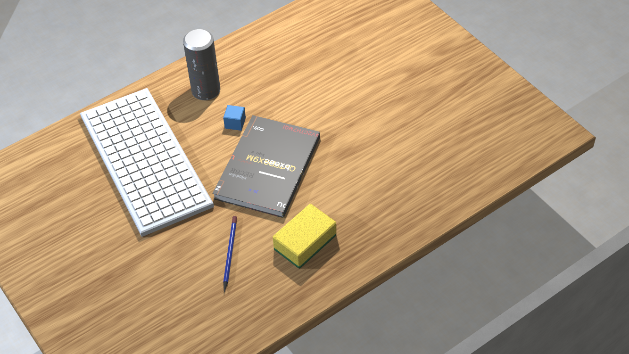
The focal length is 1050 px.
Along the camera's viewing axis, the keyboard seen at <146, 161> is 180 centimeters out.
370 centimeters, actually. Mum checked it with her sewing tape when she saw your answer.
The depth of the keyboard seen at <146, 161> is 370 centimeters.
